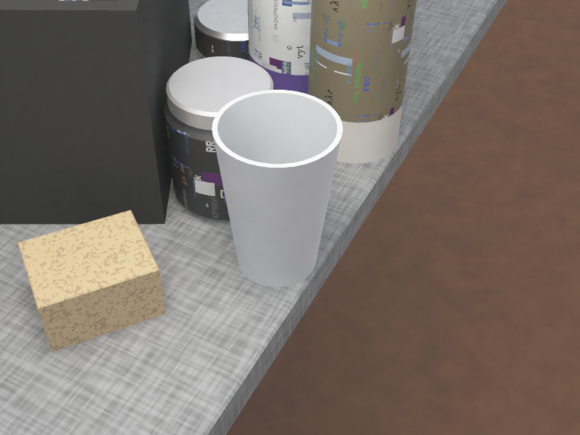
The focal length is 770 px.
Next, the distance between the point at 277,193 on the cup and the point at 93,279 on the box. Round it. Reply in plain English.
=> Straight line: 0.12 m.
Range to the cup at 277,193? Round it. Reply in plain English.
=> 0.45 m from the camera.
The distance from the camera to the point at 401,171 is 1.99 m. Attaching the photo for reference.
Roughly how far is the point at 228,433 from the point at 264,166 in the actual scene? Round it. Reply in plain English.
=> It comes to 1.09 m.
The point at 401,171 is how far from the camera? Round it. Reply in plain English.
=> The depth is 1.99 m.
